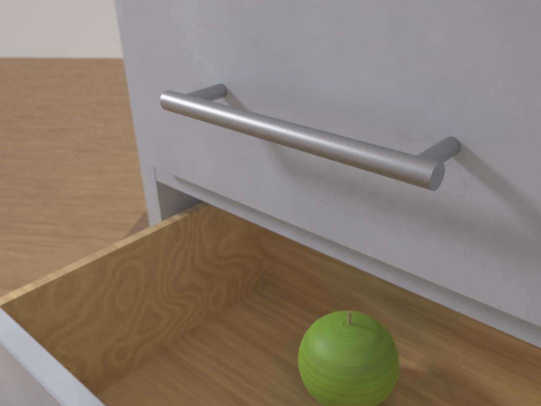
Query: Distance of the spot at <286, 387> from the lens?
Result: 41.6 centimeters
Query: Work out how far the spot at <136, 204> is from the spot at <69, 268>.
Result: 227.8 centimeters
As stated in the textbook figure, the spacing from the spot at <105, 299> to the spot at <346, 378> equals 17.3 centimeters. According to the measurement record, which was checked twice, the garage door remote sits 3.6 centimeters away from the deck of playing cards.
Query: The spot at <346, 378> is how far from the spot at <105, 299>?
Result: 17.3 centimeters
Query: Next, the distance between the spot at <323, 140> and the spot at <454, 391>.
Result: 26.2 centimeters
